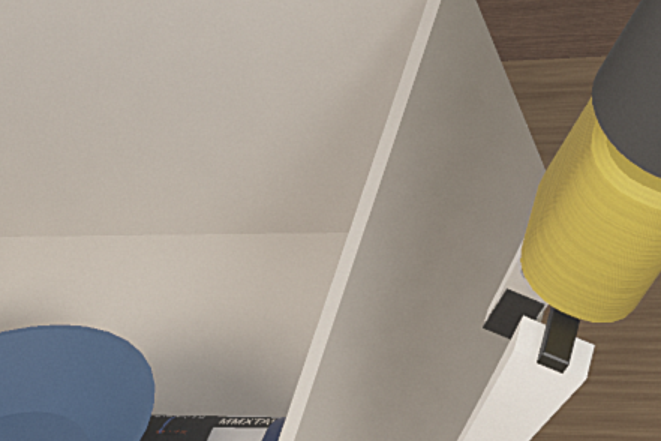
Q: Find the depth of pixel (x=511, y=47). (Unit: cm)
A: 256 centimetres
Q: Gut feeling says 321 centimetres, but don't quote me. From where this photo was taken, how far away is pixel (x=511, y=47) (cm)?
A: 256 centimetres
